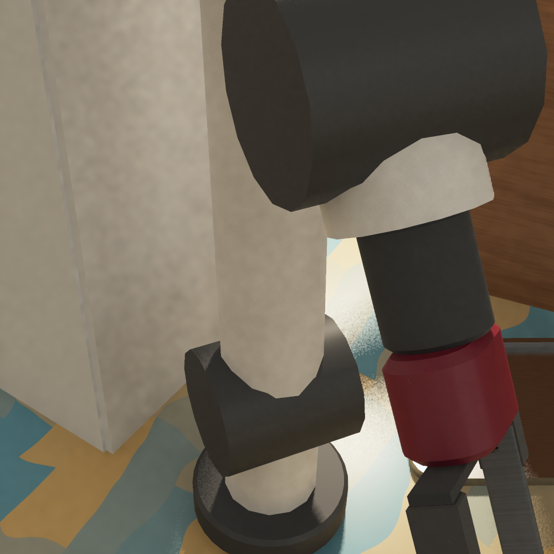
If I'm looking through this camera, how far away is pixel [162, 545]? roughly 859 millimeters
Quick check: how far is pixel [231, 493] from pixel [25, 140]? roughly 353 millimeters
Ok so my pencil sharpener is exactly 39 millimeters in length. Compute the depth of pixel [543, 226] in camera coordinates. roughly 1023 millimeters
